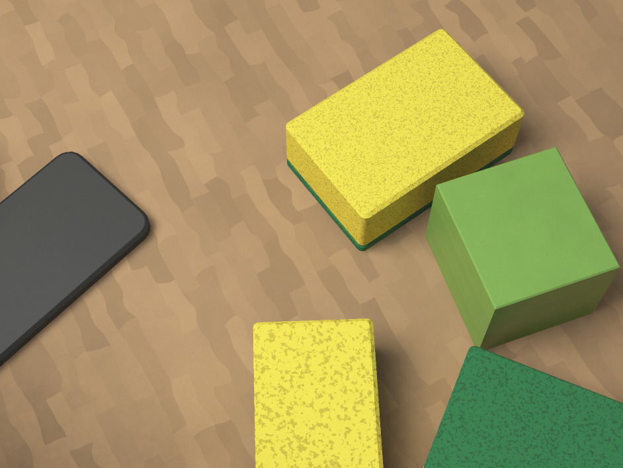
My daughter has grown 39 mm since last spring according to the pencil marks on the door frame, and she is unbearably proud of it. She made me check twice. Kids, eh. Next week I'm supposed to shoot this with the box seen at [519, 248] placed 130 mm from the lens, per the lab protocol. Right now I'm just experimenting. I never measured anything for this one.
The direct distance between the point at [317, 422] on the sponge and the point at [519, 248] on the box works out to 123 mm.
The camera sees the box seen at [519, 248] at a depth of 508 mm.
